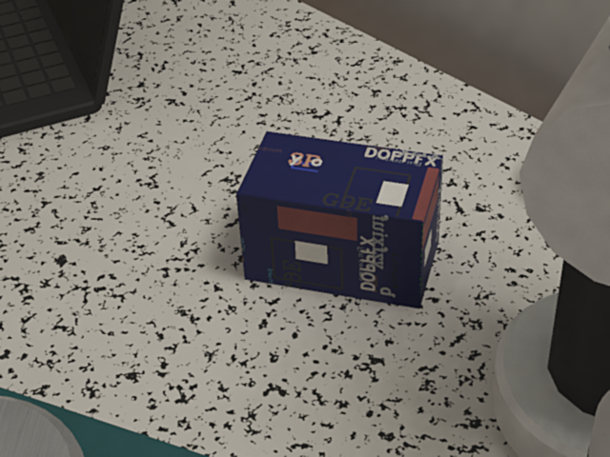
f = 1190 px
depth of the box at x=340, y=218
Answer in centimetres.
71.4
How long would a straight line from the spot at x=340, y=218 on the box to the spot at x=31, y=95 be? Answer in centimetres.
32.2
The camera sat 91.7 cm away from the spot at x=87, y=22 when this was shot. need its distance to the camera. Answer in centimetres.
91.7
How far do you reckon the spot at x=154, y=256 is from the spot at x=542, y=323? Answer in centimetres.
26.4
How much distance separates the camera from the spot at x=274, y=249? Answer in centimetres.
74.8
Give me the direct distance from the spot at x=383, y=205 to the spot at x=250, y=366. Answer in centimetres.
12.7
